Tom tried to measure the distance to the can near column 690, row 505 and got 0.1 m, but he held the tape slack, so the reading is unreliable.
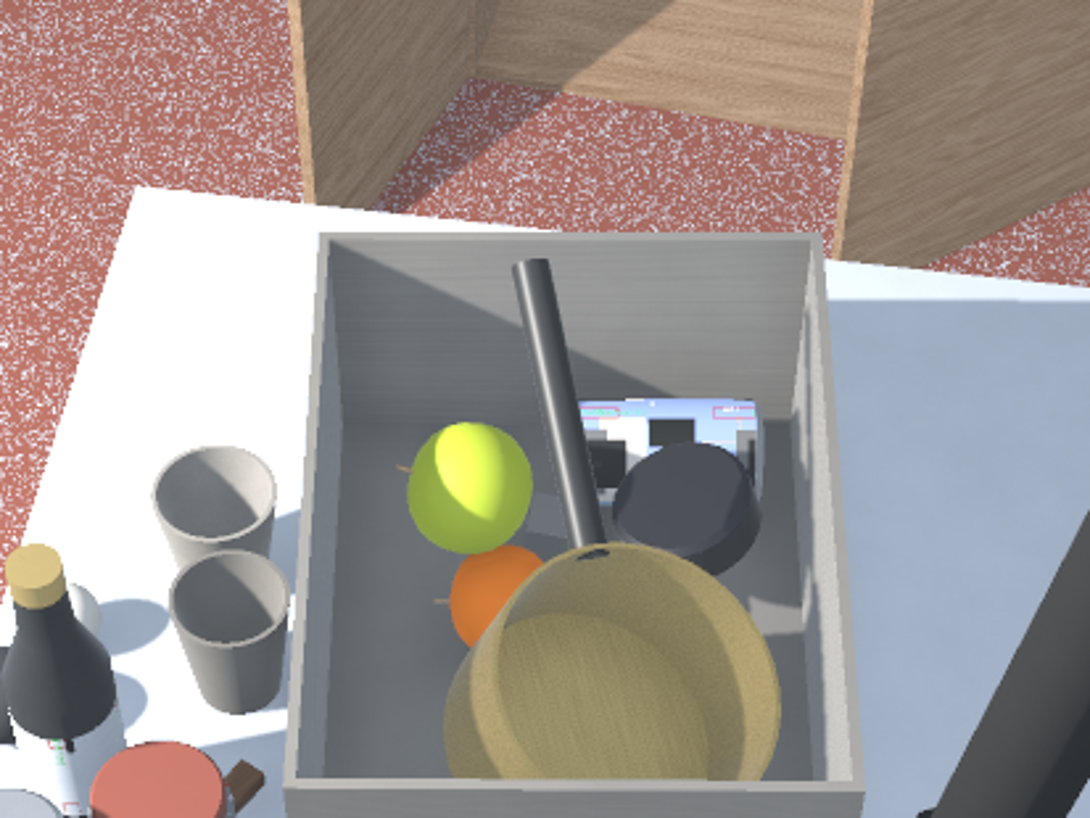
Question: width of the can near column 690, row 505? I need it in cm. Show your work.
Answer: Depth ≈ 170.6 cm
Edge pixels: (627, 477), (758, 527)
Apparent span = √((758 − 627)² + (527 − 477)²) = 140 px
Focal length ≈ 2880 px
Actual span = depth × apparent span ÷ focal length = 170.6 × 140 ÷ 2880 = 8.3 cm
